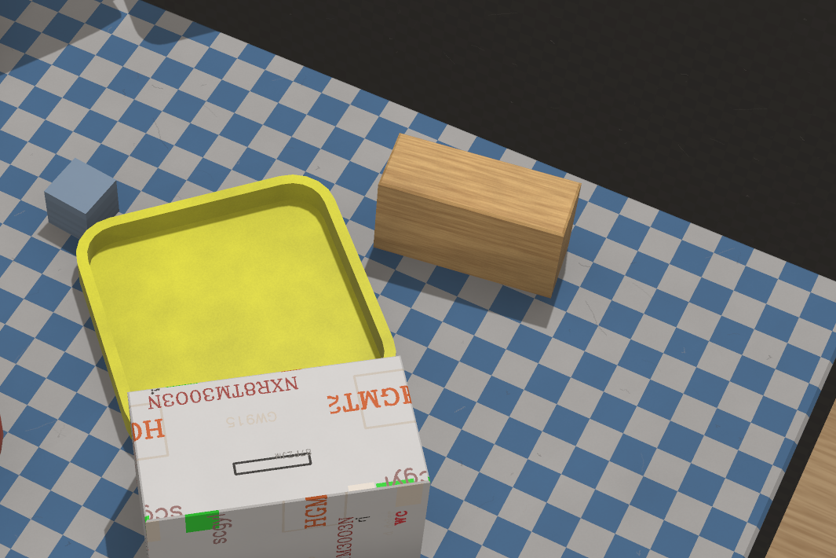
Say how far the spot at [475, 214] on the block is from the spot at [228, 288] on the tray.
13.1 centimeters
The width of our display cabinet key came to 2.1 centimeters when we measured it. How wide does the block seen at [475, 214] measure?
6.2 centimeters
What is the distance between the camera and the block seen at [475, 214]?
97.6 centimeters
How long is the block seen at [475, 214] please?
9.7 centimeters
